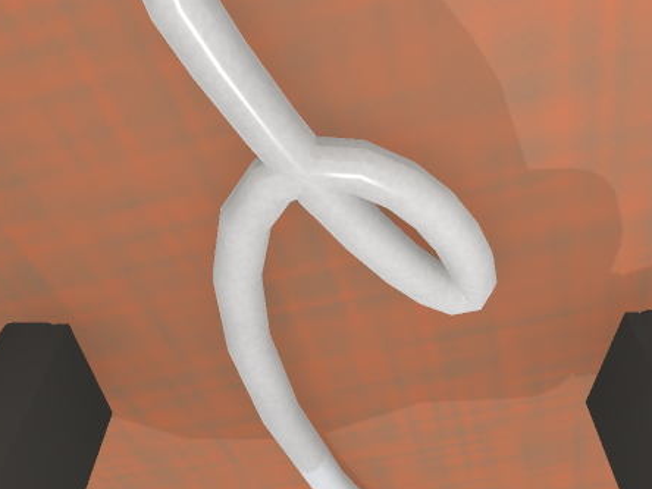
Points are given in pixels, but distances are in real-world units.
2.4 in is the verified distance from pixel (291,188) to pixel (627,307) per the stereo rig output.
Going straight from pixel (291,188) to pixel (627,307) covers 2.4 in.
